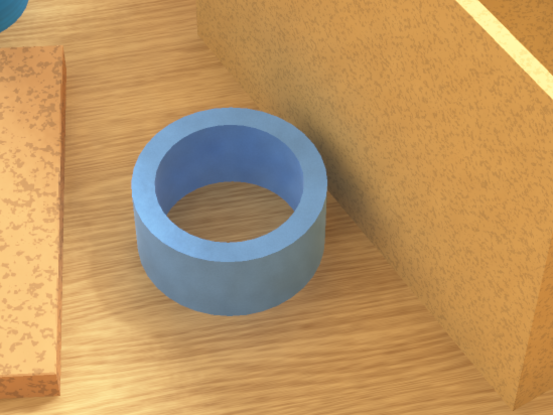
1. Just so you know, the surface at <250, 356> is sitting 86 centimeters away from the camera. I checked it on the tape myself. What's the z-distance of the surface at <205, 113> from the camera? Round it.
The depth is 89 centimeters.
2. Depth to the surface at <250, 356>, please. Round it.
That's given as 86 centimeters.
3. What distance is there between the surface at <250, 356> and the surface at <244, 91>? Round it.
Straight line: 18 centimeters.
